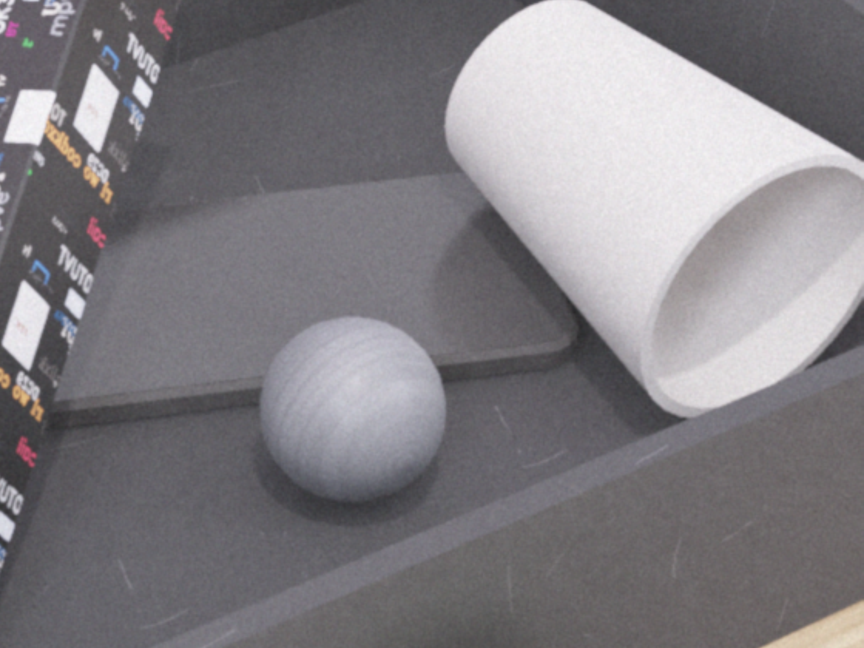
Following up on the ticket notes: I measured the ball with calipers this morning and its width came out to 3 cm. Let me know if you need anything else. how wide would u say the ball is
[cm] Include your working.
Actual span ~ 3.0 cm (from the question)
So the width is 3.0 cm.
